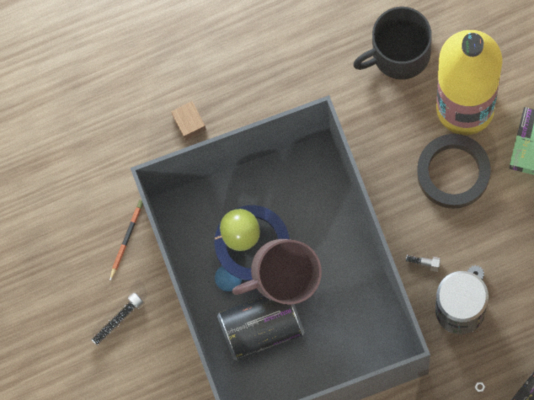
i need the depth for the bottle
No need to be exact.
About 3m.
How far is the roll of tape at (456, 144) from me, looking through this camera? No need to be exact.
It's 3.2m away.
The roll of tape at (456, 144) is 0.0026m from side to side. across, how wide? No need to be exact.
About 0.1m, going by the photo. Is 0.0026m a typo?
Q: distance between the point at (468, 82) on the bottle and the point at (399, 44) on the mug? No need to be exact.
0.3m
